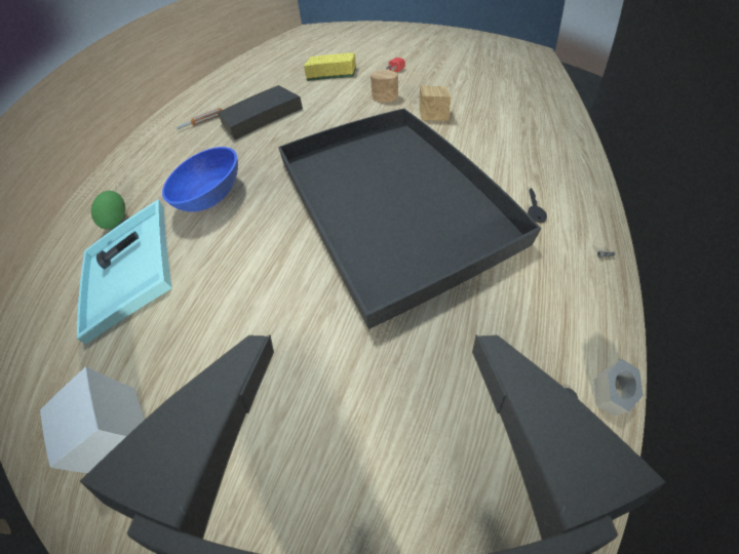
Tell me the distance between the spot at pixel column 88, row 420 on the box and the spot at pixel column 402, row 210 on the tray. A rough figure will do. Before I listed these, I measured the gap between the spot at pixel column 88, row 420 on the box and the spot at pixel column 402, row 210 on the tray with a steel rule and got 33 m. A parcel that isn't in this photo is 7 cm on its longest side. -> It looks closer to 33 cm, so I'd double-check that 33 m.
